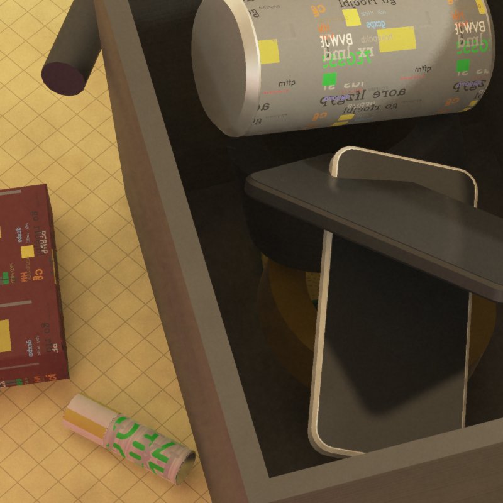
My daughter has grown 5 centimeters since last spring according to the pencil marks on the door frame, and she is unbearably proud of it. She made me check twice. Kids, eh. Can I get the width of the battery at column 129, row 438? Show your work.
Distance from the camera ≈ 119.1 cm
Opposite edges: (120, 455), (137, 421)
Span in the image = √((137 - 120)² + (455 - 421)²) = 38 px
Focal length ≈ 2490 px
True span = distance from the camera · span in the image / focal length = 119.1 · 38 / 2490 = 1.8 cm
